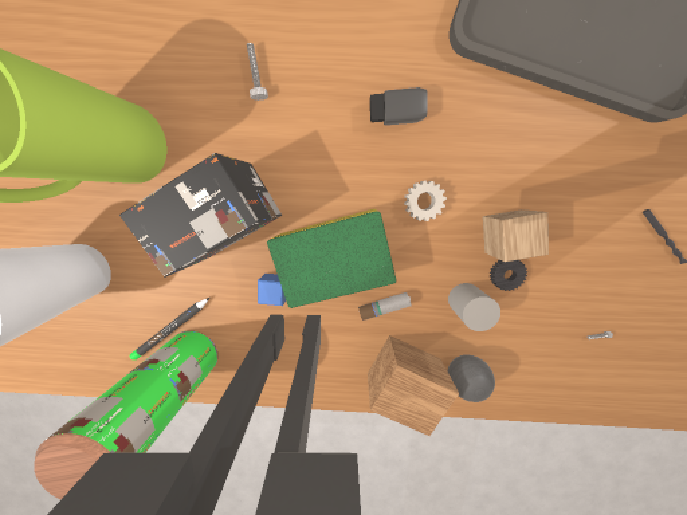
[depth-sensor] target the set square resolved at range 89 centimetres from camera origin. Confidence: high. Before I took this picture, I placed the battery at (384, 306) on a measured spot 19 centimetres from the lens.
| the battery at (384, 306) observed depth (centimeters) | 19 |
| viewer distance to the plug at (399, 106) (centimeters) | 16 |
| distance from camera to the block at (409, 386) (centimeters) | 17 |
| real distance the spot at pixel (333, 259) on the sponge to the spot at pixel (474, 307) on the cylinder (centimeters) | 9 |
